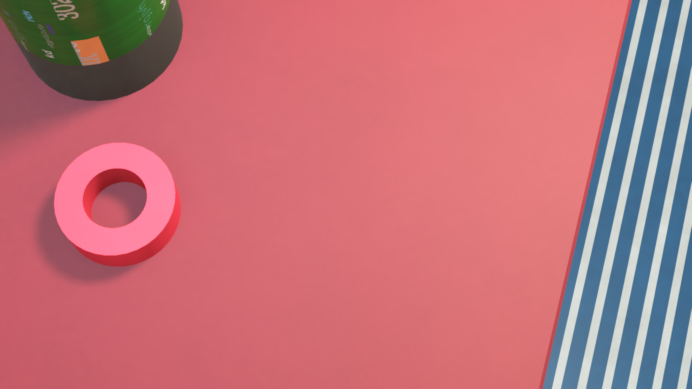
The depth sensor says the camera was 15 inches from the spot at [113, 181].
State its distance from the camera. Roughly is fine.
The stated value is 15 inches.

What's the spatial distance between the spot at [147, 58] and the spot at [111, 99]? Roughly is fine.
I get 1 inch.

